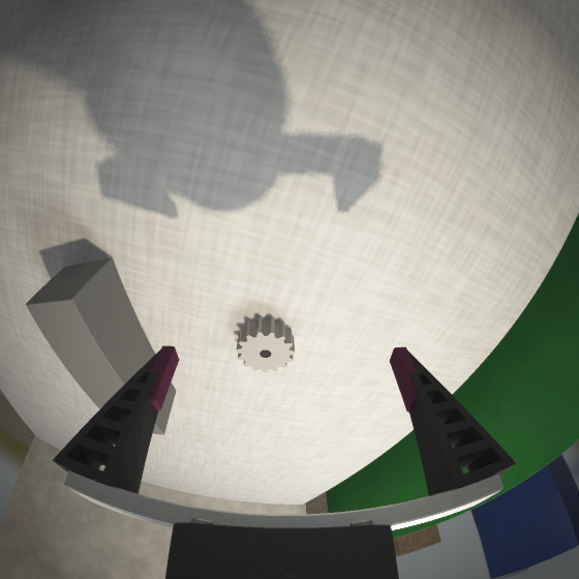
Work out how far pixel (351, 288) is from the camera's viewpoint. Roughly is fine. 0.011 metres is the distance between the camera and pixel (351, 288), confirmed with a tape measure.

It looks closer to 0.21 metres, so I'd double-check that 0.011 metres.

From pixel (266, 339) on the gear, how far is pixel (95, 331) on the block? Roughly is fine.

0.13 metres

